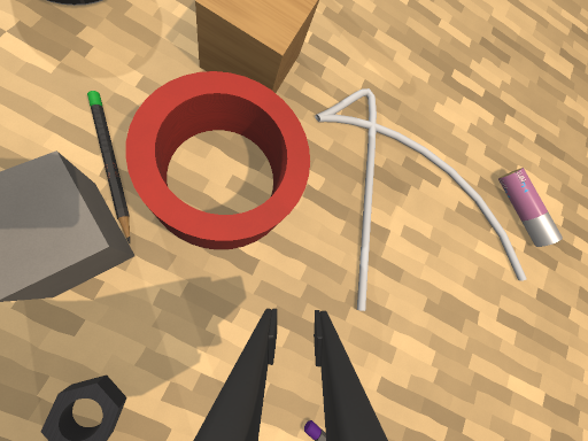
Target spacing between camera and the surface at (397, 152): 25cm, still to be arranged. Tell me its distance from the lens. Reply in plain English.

27.2cm, roughly.

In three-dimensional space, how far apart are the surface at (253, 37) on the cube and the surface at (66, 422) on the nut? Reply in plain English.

I get 24.5cm.

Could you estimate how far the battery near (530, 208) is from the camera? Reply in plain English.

I'd say 27.4cm.

